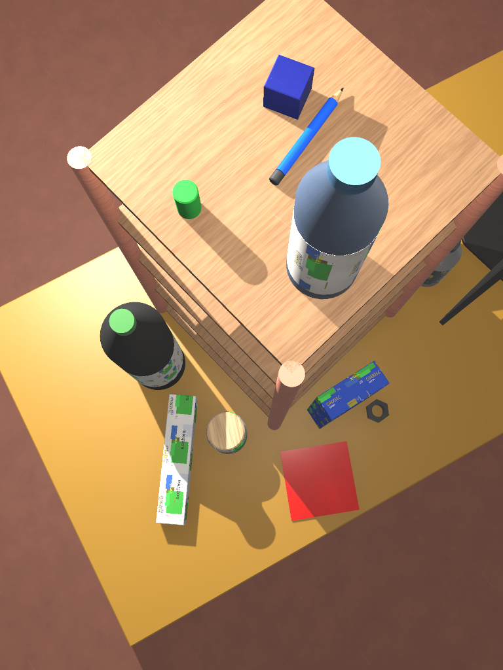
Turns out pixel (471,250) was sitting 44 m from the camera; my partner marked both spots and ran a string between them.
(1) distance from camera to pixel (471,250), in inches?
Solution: I think there's been a mix-up: it looks like 44.5 in, not 44 m.
